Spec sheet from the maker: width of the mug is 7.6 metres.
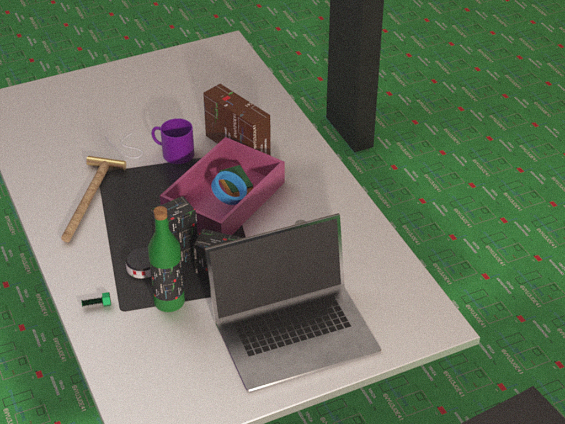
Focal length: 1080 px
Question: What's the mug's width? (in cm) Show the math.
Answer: 7.6 metres can't be right, so I'll go by the picture.
Depth ≈ 304.3 cm
Edge pixels: (162, 148), (192, 133)
Apparent size = sqrt((192 - 162)^2 + (148 - 133)^2) = 34 px
True size = depth * apparent size / focal length = 304.3 * 34 / 1080 = 9.6 cm
